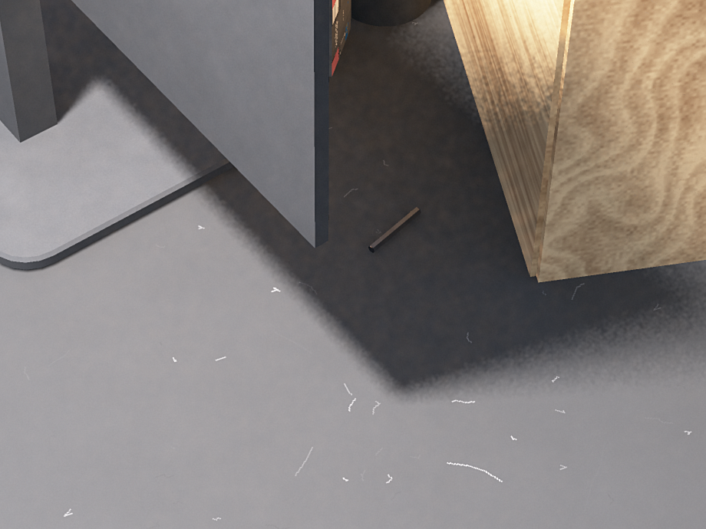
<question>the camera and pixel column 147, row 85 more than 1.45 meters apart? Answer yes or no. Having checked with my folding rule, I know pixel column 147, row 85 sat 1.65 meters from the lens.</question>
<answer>Yes.</answer>
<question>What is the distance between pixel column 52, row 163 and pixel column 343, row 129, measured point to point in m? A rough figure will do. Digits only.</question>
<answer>0.24</answer>
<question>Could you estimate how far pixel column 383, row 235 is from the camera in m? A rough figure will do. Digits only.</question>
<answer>1.56</answer>
